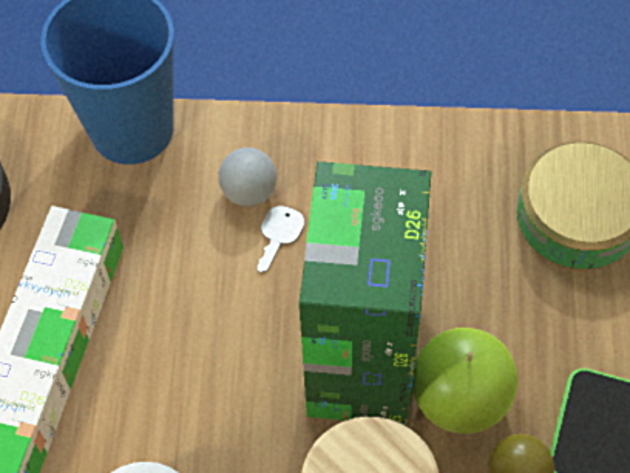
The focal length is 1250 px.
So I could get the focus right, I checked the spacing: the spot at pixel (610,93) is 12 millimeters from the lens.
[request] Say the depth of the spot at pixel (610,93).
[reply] That 12 millimeters doesn't fit this picture. I'd estimate 1764 millimeters.
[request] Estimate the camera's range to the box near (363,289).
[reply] 648 millimeters
